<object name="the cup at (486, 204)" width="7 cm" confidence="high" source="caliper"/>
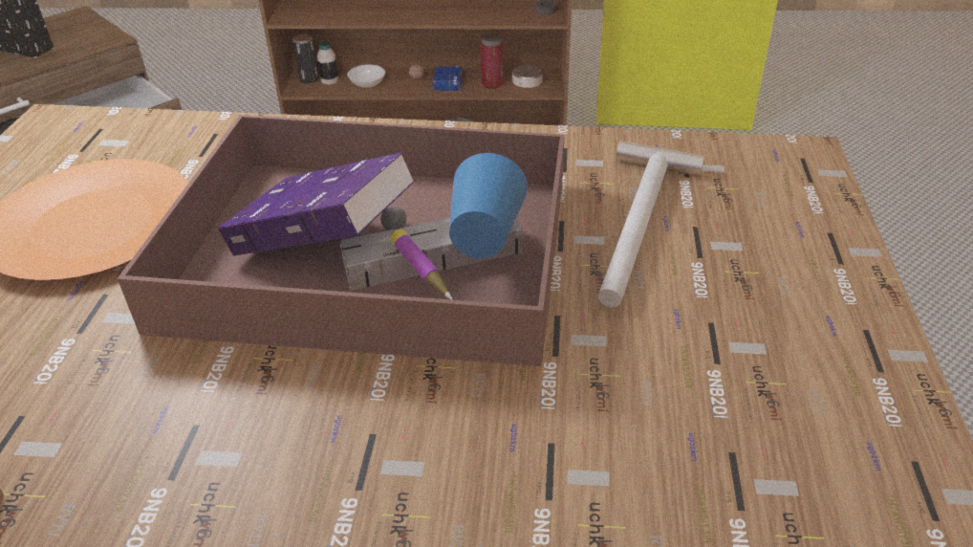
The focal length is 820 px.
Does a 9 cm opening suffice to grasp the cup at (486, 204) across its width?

Yep.

